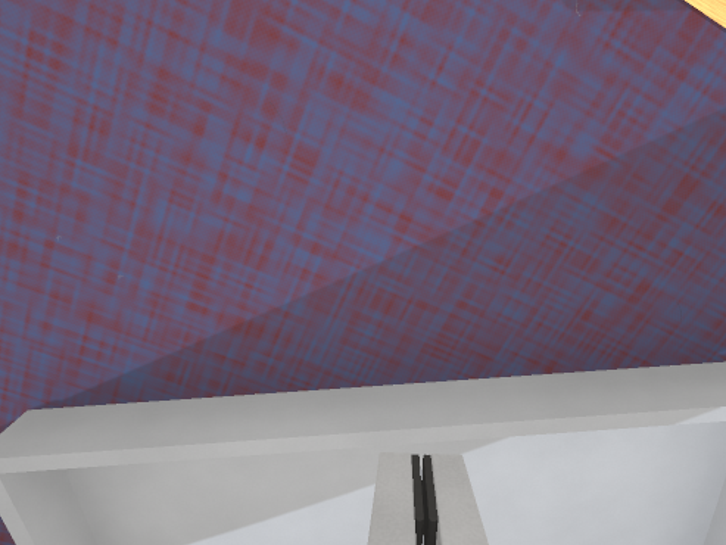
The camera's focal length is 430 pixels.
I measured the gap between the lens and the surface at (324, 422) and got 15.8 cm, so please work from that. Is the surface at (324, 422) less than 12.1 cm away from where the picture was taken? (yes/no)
no
